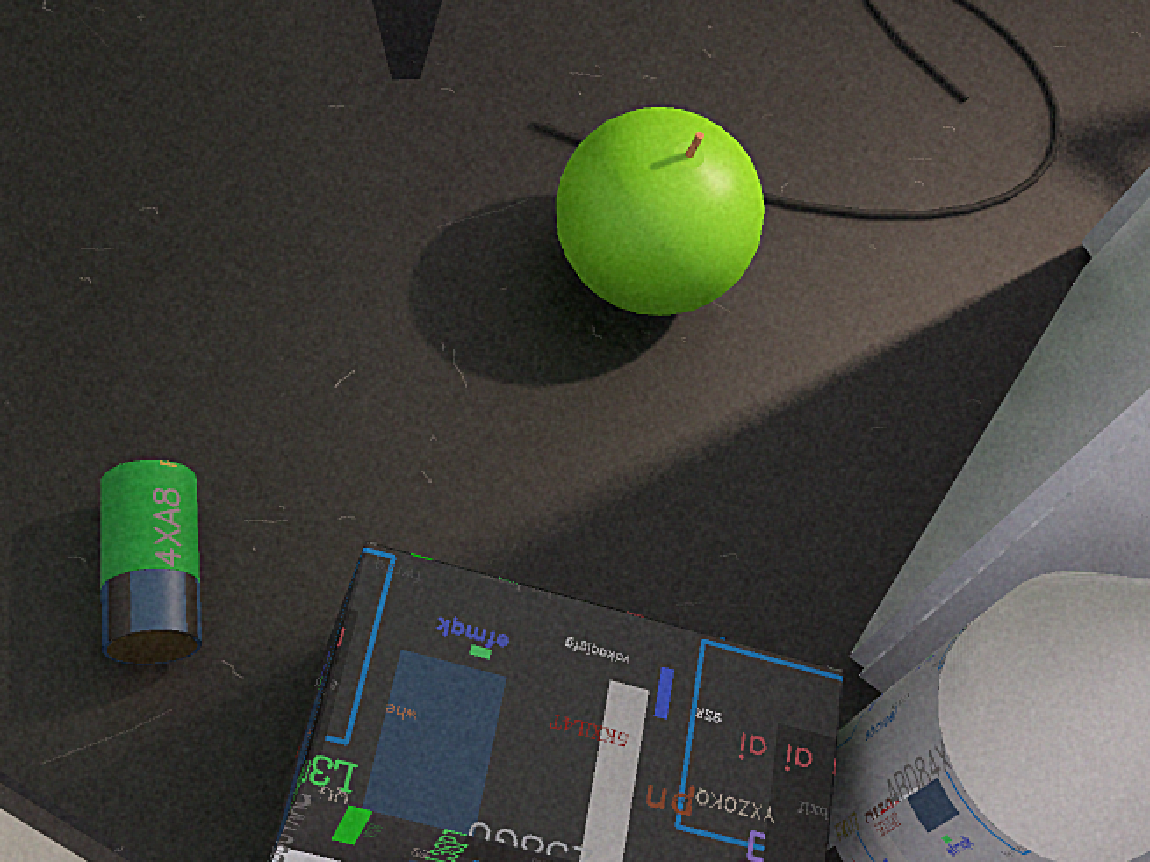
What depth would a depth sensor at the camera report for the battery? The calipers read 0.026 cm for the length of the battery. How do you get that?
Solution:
0.026 cm can't be right, so I'll go by the picture.
True size ≈ 5.4 cm
Edge pixels: (149, 460), (152, 662)
Apparent size = sqrt((152 - 149)^2 + (662 - 460)^2) = 202 px
Focal length ≈ 1690 px
Depth = focal length * true size / apparent size = 1690 * 5.4 / 202 = 45.2 cm
